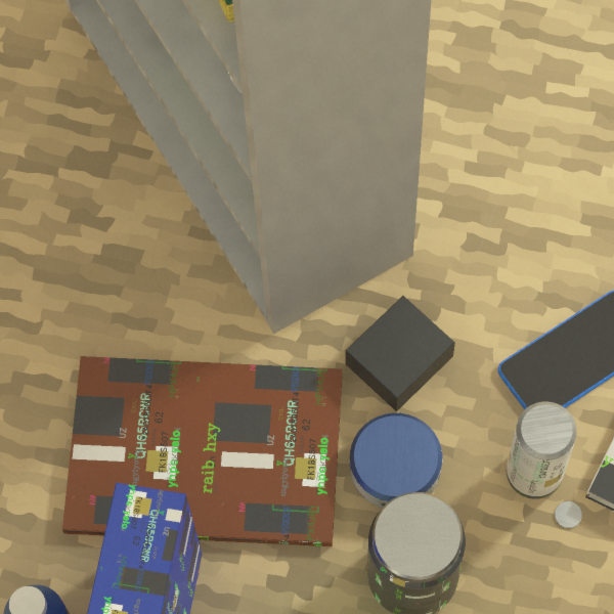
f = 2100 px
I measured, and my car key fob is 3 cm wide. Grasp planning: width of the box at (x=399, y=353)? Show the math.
Distance ≈ 195.4 cm
Opposite edges: (367, 384), (431, 321)
Apparent size = √((431 − 367)² + (384 − 321)²) = 90 px
True size = distance × apparent size / focal length = 195.4 × 90 / 2100 = 8.4 cm
